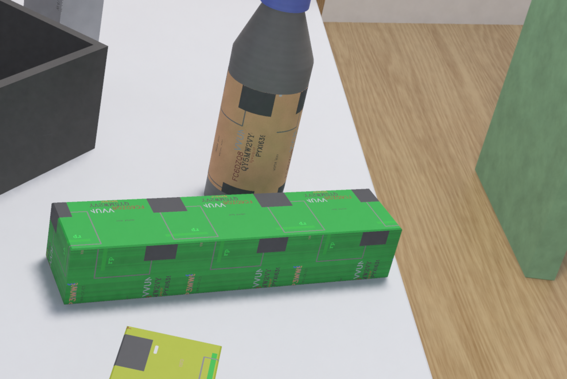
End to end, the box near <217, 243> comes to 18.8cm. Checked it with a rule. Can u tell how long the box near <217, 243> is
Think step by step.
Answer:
Real span = 18.8 cm (from the question)
No estimate is needed, so the answer is 18.8 cm.
